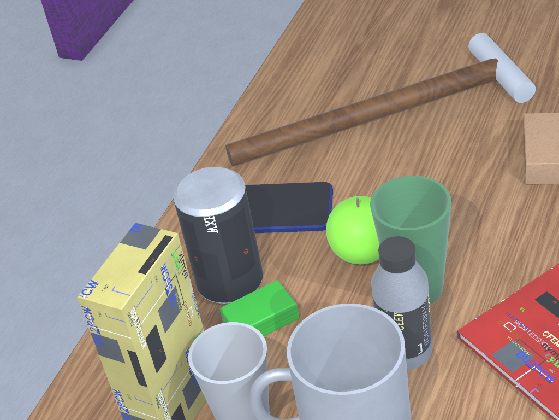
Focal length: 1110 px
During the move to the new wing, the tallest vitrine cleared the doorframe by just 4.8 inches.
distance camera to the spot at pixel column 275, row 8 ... 108.3 inches
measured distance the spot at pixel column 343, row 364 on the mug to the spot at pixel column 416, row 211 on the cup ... 6.6 inches
